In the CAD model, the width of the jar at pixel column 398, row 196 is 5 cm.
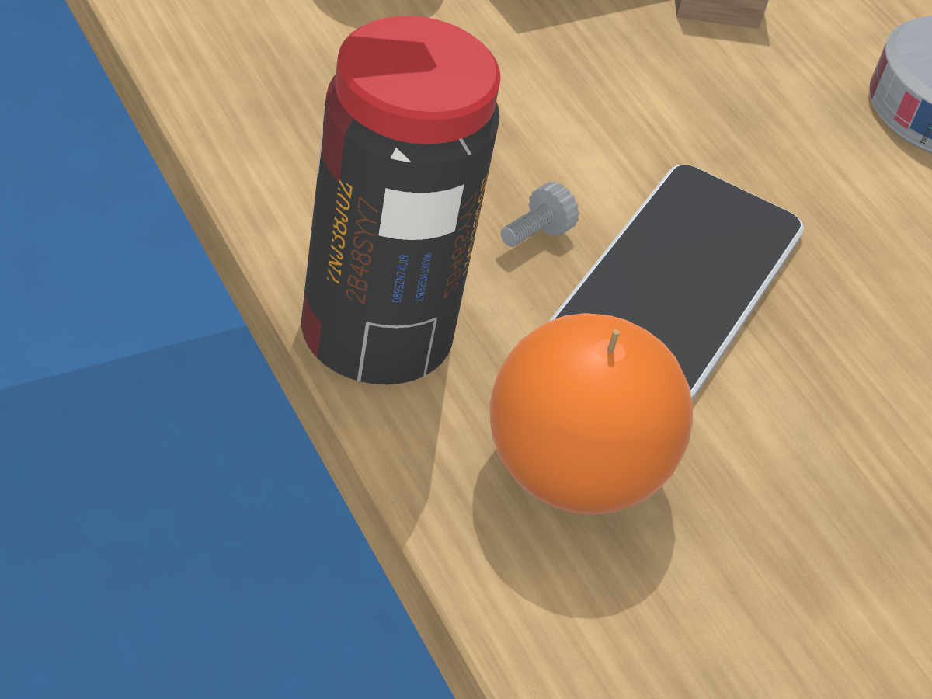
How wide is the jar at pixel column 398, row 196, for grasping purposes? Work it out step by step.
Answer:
True span ≈ 5.0 cm (as stated)
No estimate is needed, so the answer is 5.0 cm.
